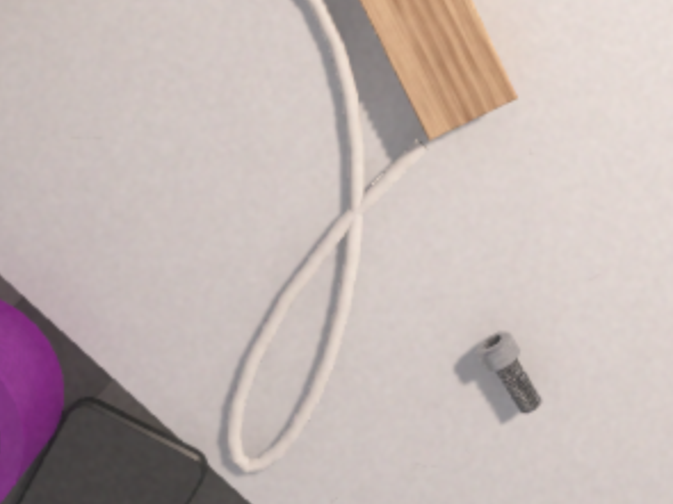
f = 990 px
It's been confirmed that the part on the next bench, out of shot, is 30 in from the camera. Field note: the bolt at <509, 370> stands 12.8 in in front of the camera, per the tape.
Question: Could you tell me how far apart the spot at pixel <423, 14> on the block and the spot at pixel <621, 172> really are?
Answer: Straight line: 3.3 in.

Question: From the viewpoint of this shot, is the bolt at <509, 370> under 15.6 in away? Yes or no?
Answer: yes

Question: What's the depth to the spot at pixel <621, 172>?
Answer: That's 12.3 in.

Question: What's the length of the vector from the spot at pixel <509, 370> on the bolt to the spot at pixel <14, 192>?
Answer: It comes to 6.7 in.

